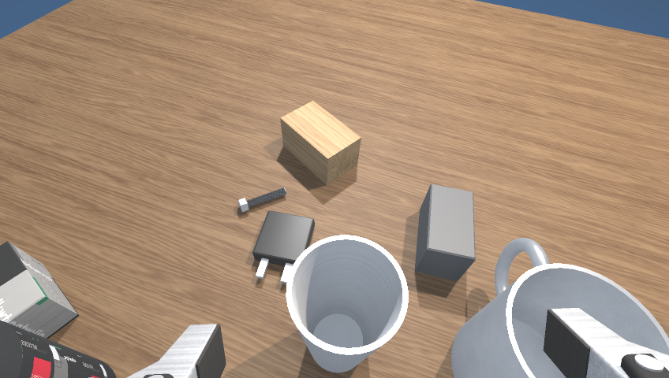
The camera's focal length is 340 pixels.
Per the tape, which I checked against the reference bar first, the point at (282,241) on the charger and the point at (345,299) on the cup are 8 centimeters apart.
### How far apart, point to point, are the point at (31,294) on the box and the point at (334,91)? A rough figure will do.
About 37 centimeters.

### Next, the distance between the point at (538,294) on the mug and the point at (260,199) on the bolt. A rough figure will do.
About 24 centimeters.

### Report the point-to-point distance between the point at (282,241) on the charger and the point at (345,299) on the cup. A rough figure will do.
8 centimeters.

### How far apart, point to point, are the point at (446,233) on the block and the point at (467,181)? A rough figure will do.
About 12 centimeters.

